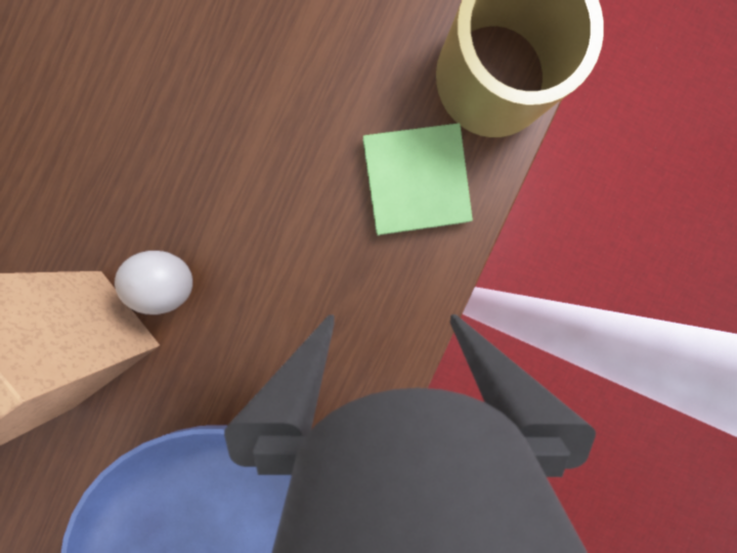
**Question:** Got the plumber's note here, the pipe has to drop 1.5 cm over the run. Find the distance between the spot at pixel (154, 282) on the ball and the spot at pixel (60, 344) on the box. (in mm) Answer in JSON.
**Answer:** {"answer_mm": 53}

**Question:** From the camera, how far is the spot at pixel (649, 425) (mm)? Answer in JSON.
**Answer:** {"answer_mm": 1218}

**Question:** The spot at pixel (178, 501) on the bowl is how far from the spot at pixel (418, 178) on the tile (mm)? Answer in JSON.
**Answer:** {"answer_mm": 302}

